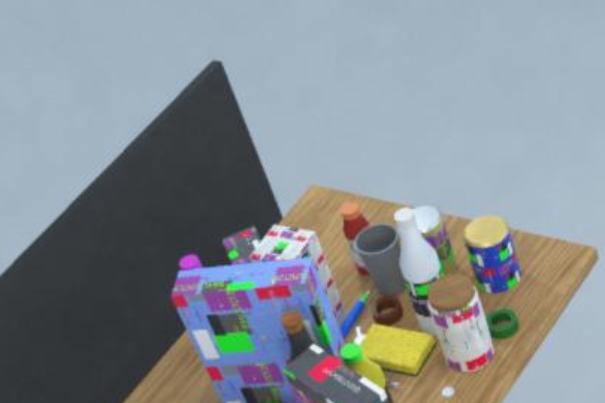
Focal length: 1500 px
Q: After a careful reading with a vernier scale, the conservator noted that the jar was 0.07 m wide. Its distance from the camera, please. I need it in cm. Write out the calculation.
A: True span = 7.0 cm (from the question)
Endpoints: (437, 329), (483, 315)
Span in pixels = √((483 - 437)² + (329 - 315)²) = 48 px
Distance from the camera = focal length × true span / span in pixels = 1500 × 7.0 / 48 = 218.8 cm
